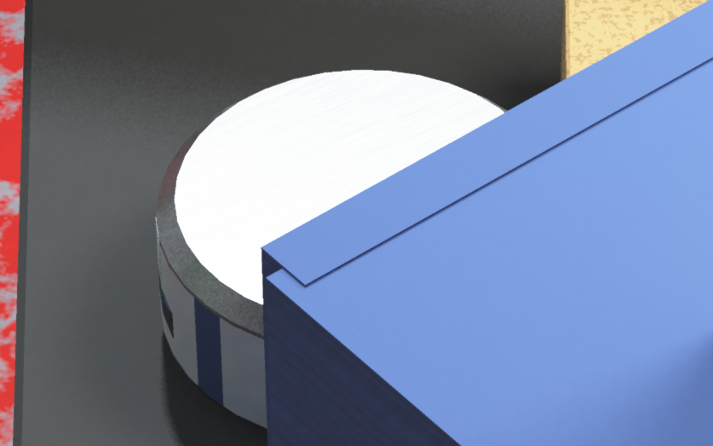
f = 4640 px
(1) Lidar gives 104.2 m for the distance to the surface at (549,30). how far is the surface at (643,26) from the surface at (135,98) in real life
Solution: 12.1 centimetres
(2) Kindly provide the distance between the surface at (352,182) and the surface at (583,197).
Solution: 19.4 centimetres
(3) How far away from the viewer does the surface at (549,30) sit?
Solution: I think there's been a mix-up: it looks like 104.2 centimetres, not 104.2 m.
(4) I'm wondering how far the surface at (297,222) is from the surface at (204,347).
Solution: 3.2 centimetres
